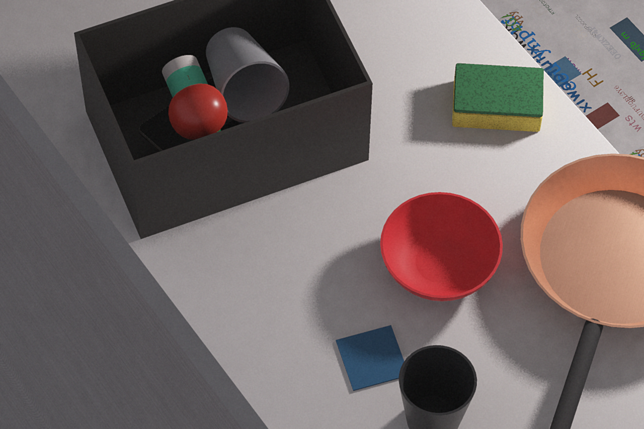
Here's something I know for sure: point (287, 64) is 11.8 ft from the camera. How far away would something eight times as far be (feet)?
94.4 ft
